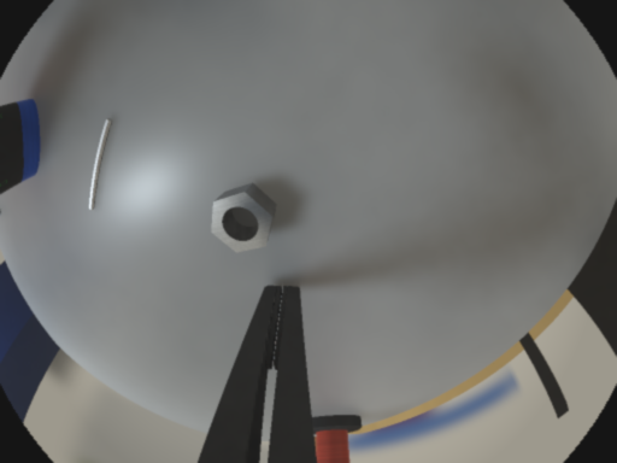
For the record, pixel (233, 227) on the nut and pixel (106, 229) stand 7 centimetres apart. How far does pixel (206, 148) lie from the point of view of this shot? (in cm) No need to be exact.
5
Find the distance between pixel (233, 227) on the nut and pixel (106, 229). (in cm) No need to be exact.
7
